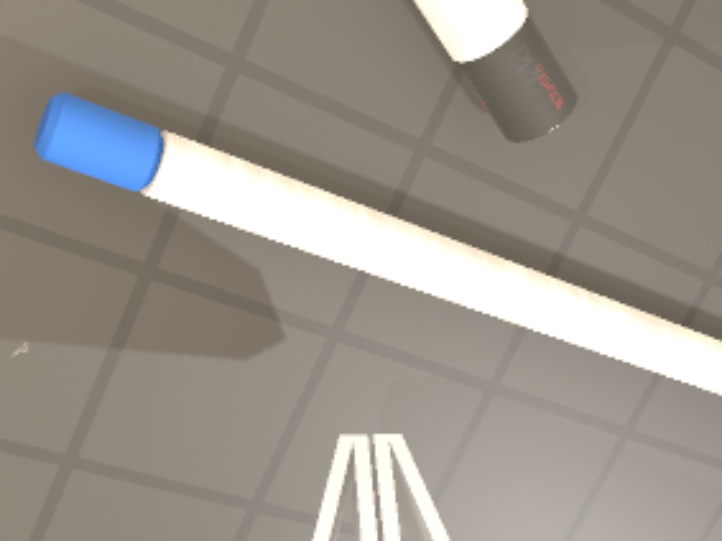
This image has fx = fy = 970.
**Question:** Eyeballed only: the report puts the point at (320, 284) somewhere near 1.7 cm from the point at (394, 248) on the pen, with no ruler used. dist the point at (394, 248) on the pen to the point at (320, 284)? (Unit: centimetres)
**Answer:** 1.3

